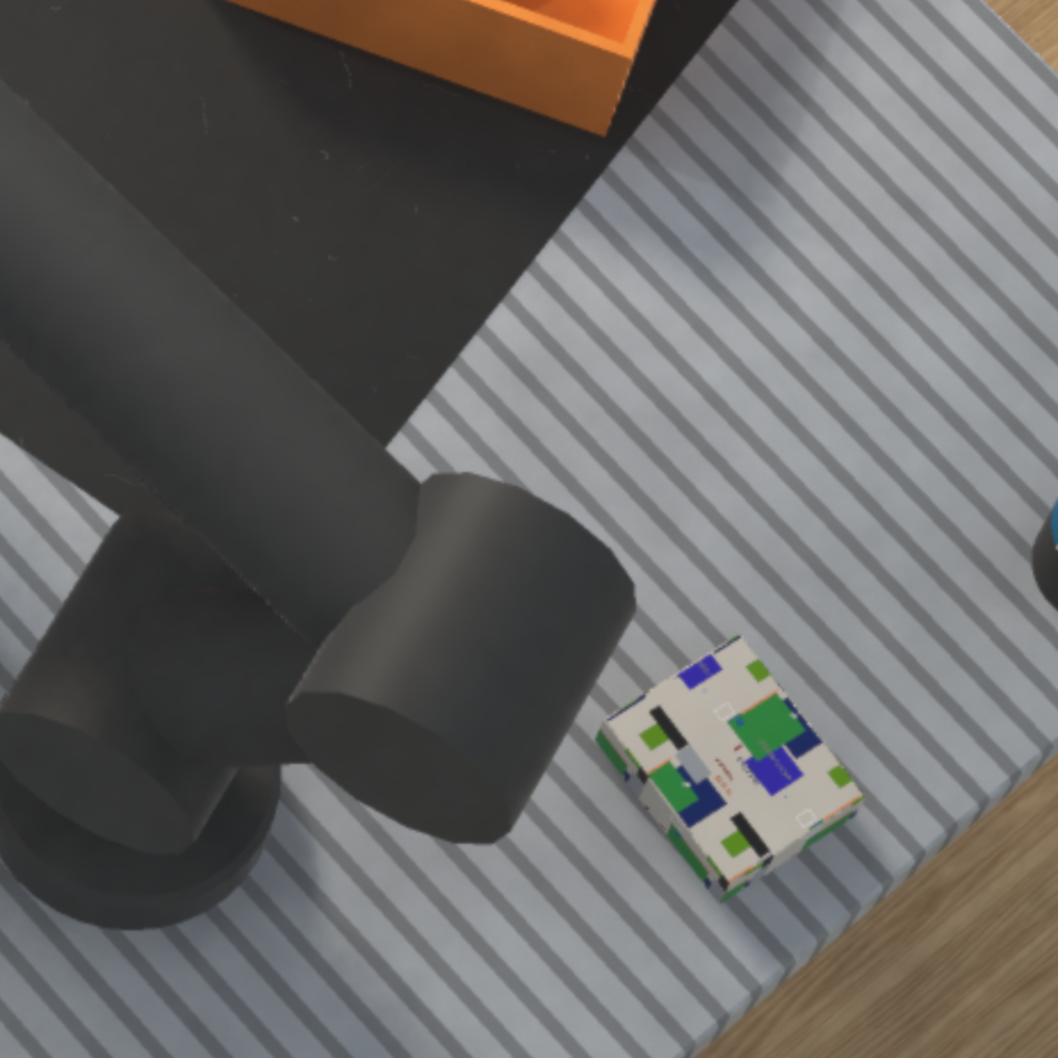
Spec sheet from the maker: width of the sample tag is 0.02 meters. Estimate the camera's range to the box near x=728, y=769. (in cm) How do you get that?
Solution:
Physical size ≈ 8.2 cm
Opposite edges: (657, 822), (800, 713)
Apparent size = √((800 − 657)² + (822 − 713)²) = 180 px
Focal length ≈ 5620 px
Distance from the camera = focal length × physical size ÷ apparent size = 5620 × 8.2 ÷ 180 = 256.0 cm
